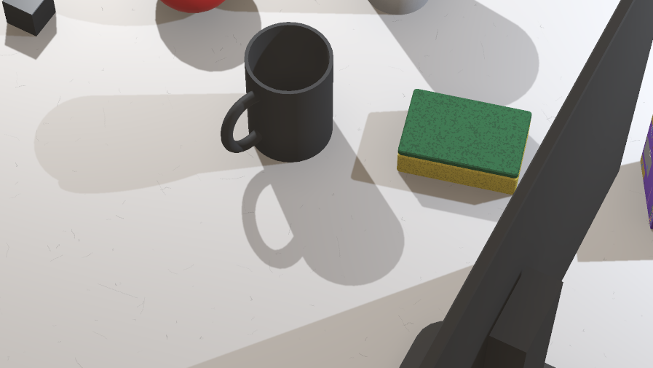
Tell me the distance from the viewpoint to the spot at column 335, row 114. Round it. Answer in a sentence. It's about 153 centimetres away.
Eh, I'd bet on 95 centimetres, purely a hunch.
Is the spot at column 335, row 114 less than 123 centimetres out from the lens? no
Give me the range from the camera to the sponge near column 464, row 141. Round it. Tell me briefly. Depth: 148 centimetres.
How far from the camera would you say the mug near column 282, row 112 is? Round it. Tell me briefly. 145 centimetres from the camera.
